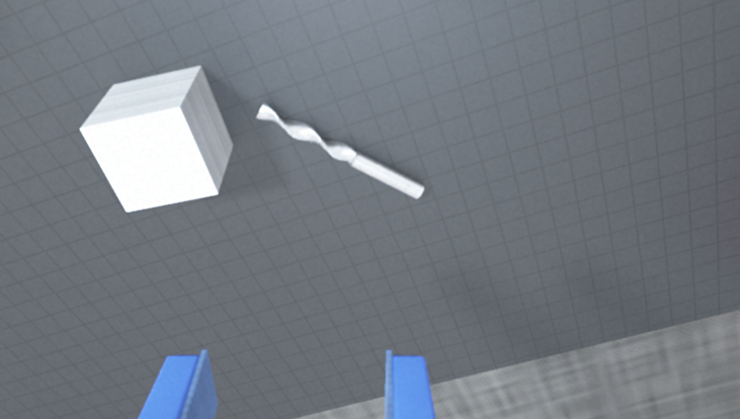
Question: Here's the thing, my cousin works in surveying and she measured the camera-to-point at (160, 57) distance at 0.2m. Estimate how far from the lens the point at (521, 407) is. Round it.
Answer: 0.32m

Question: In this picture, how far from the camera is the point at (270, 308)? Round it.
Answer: 0.27m

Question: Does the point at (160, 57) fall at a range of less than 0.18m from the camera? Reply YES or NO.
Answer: NO

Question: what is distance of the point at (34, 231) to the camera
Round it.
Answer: 0.24m

